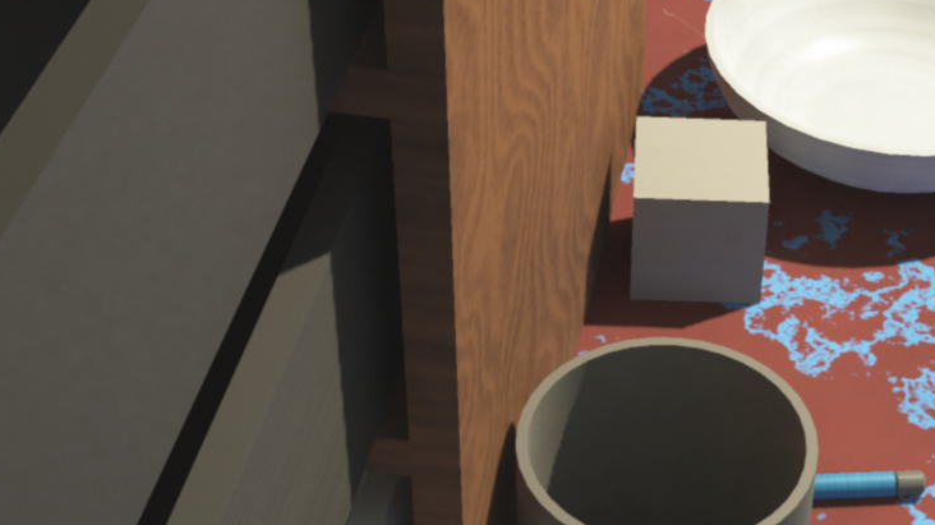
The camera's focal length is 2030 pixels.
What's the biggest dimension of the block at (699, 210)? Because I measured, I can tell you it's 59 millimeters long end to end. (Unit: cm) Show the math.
True size = 5.9 cm (as stated)
No estimate is needed, so the answer is 5.9 cm.
